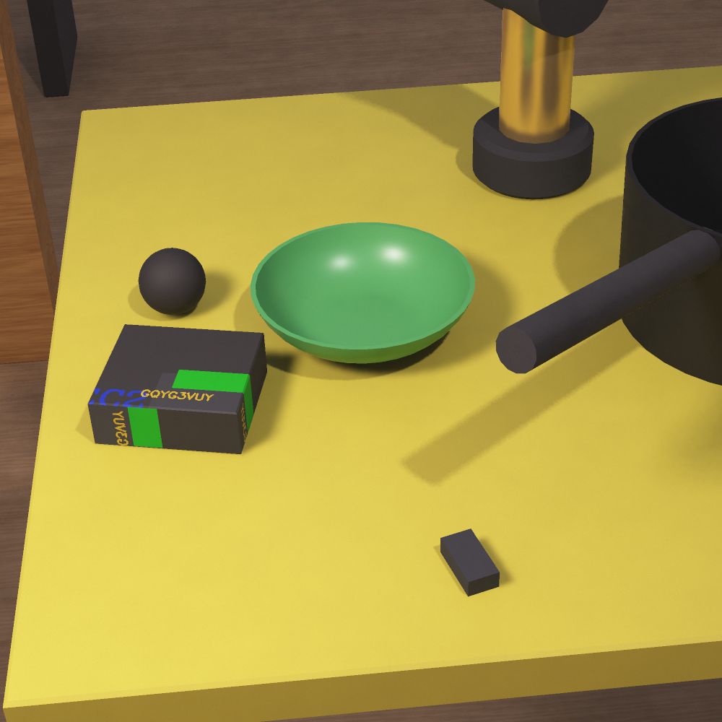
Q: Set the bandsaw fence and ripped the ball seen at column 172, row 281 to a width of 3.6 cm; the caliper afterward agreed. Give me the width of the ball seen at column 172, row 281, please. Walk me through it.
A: Physical size ~ 3.6 cm (your figure)
There's nothing to calculate: the width is 3.6 cm.
